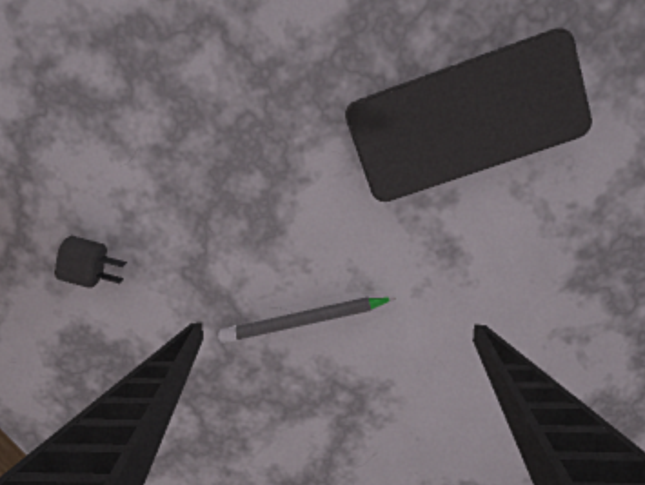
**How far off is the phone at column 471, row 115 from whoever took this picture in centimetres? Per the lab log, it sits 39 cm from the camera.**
39

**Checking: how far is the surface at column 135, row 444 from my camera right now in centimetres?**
13

